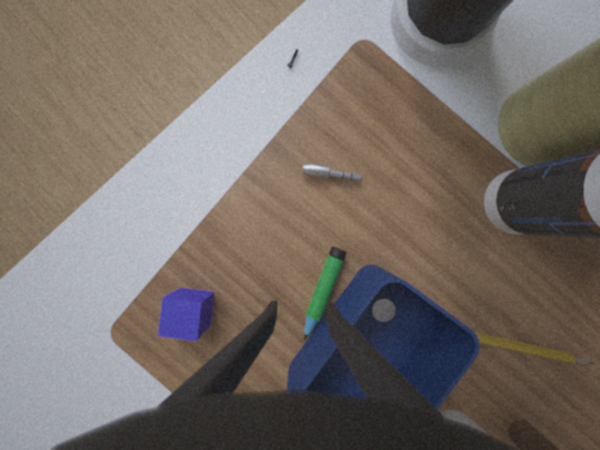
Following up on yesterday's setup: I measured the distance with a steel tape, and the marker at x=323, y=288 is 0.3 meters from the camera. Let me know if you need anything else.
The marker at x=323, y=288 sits 0.3 meters from the camera.
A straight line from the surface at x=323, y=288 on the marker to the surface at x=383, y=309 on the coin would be 0.079 meters long.
